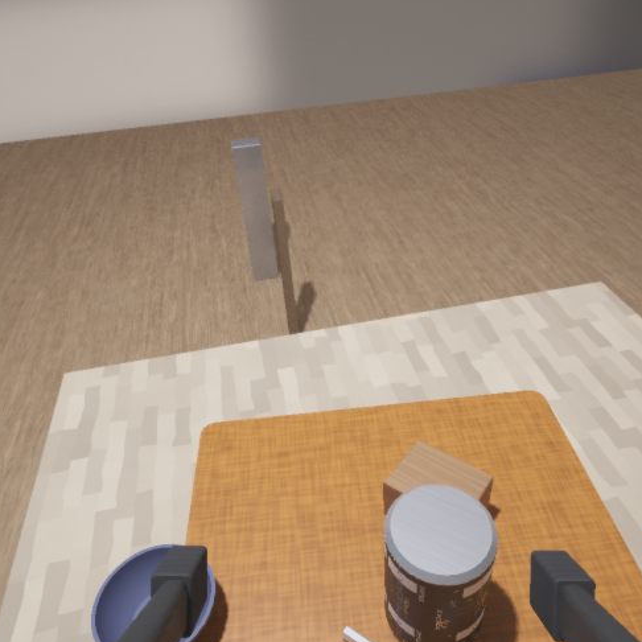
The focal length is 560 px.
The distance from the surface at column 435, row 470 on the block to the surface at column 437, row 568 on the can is 14 centimeters.
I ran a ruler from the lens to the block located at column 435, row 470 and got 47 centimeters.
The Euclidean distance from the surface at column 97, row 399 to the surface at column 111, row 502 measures 15.1 centimeters.
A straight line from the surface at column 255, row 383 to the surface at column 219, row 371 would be 5 centimeters long.
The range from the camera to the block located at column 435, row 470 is 47 centimeters.
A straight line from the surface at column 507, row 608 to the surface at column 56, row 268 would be 263.4 centimeters long.
